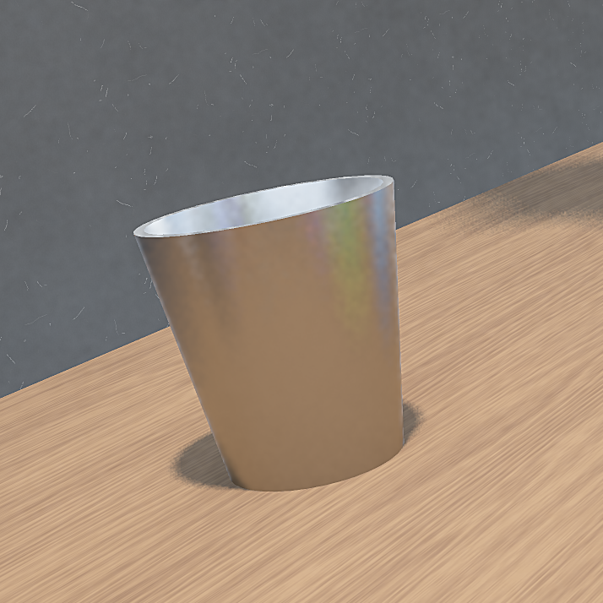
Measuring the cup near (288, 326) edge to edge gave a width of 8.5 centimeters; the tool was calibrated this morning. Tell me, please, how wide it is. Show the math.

Real size: about 8.5 cm (your figure)
So the width is 8.5 cm.
